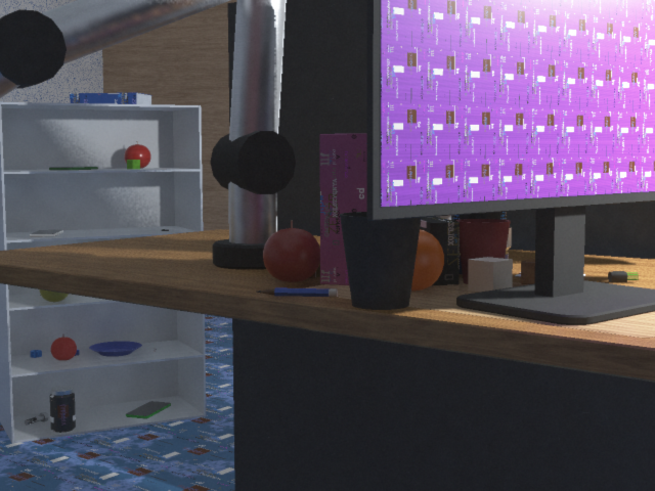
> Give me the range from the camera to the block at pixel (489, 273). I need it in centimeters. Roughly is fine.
111 centimeters
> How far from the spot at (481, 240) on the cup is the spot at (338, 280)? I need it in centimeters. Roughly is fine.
19 centimeters
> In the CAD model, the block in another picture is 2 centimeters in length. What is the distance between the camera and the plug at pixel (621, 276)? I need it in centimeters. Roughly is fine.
119 centimeters
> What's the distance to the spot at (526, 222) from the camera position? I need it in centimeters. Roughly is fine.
162 centimeters
